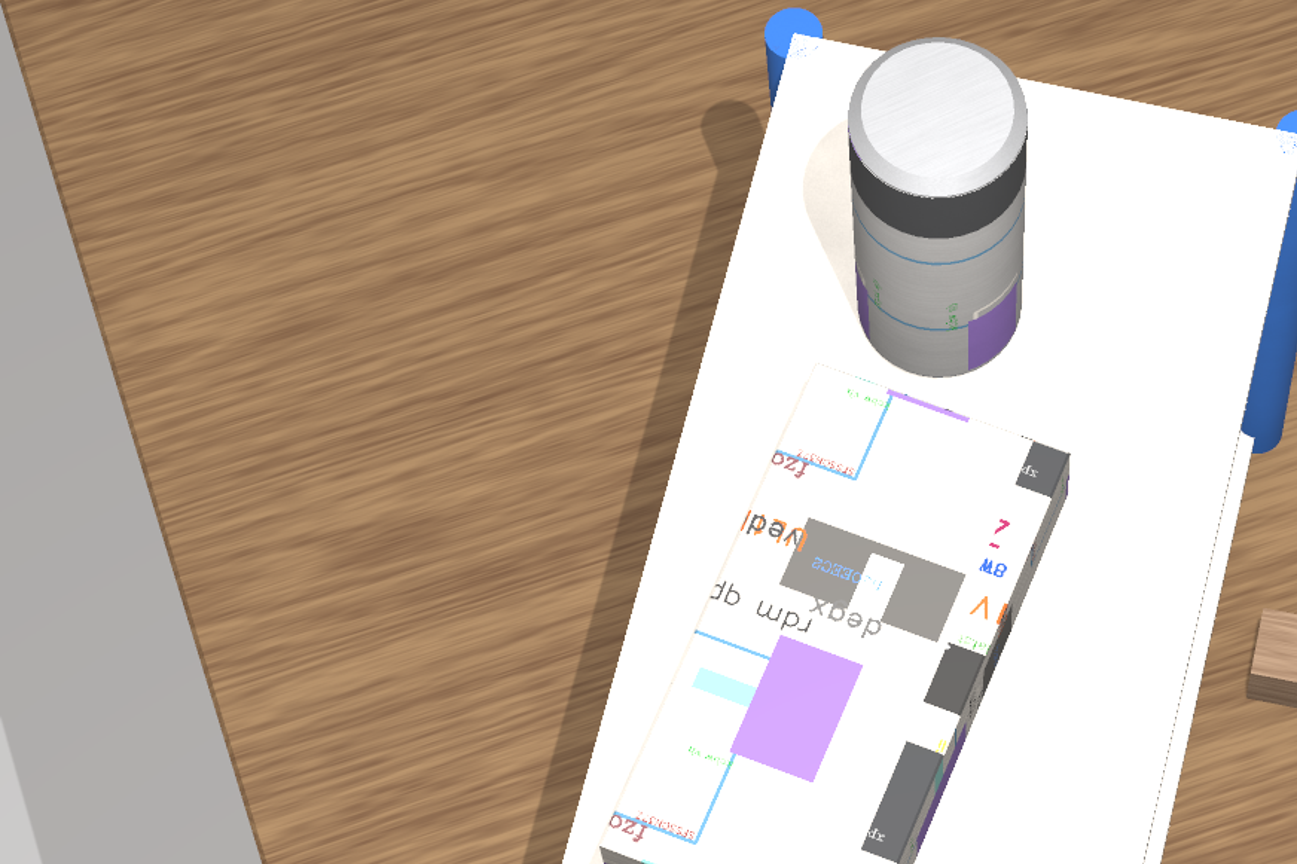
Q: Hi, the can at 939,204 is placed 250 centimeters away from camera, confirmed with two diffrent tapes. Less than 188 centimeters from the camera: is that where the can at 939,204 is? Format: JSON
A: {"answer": false}
